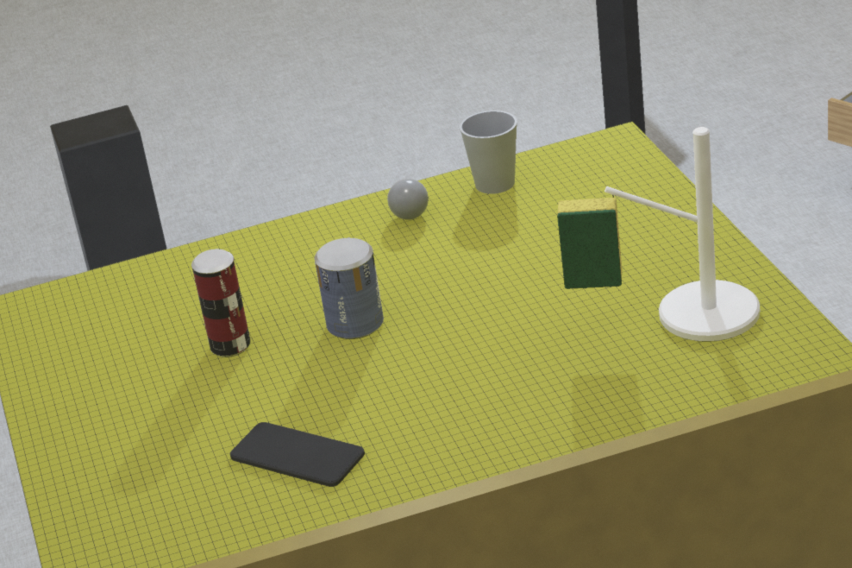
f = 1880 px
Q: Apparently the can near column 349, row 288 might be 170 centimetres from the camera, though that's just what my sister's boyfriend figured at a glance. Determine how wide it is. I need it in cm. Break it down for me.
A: Distance ≈ 235.6 cm
Edge pixels: (321, 293), (378, 283)
Apparent span = √((378 - 321)² + (293 - 283)²) = 58 px
Physical span = distance × apparent span / focal length = 235.6 × 58 / 1880 = 7.3 cm
